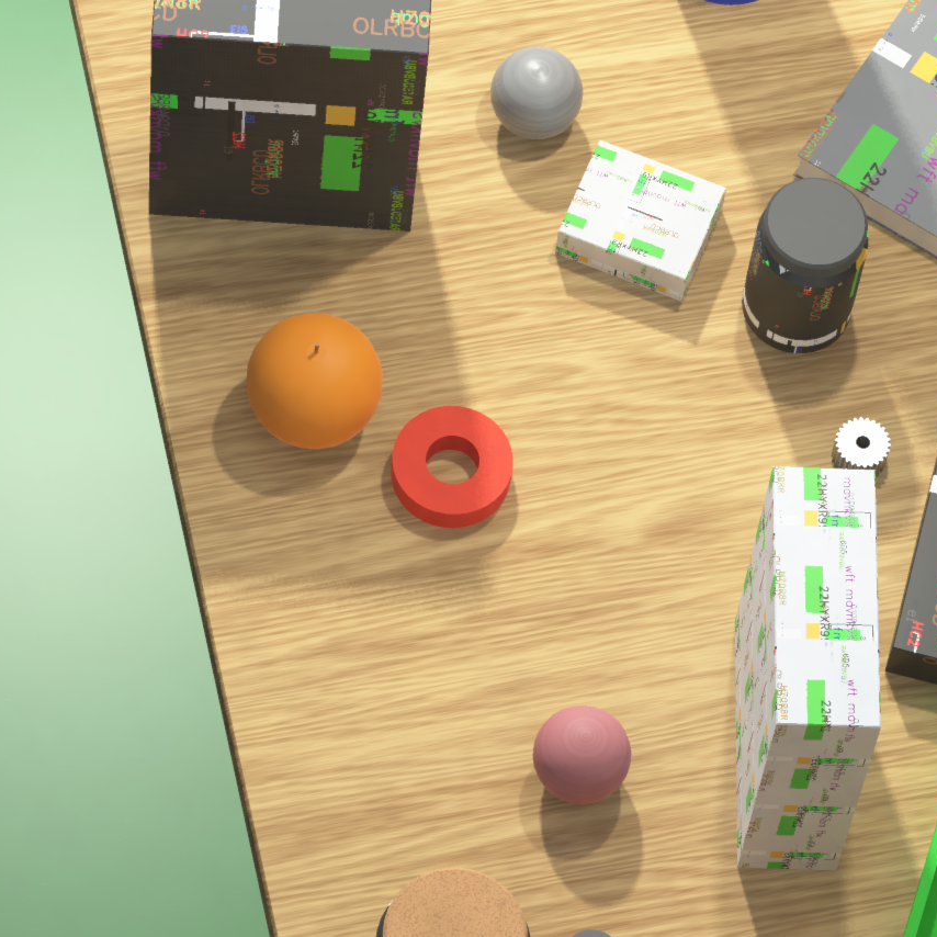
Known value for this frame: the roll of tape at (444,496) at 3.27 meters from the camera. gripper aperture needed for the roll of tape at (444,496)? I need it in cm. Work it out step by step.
Distance ≈ 327.0 cm (from the question)
Edge pixels: (391, 466), (511, 466)
Size in pixels = 511 − 391 = 120 px
Focal length ≈ 5530 px
Real size = distance × size in pixels ÷ focal length = 327.0 × 120 ÷ 5530 = 7.1 cm
